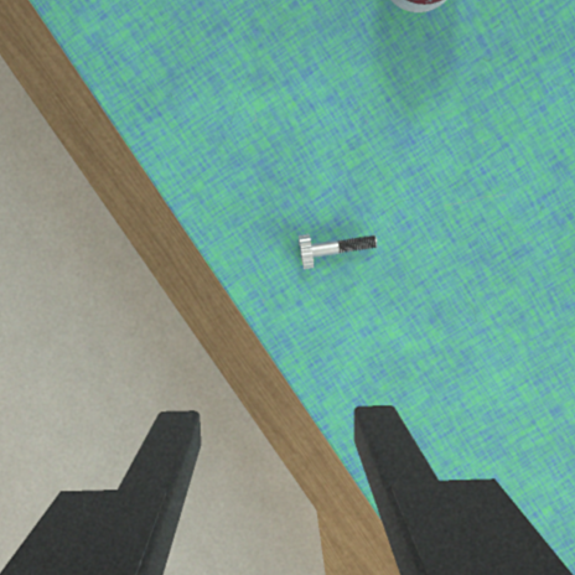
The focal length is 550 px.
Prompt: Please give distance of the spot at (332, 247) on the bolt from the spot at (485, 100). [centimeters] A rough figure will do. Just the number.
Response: 14

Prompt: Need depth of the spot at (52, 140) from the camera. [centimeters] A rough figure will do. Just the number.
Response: 123

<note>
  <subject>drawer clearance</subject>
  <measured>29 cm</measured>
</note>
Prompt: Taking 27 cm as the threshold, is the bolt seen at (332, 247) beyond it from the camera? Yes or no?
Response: yes

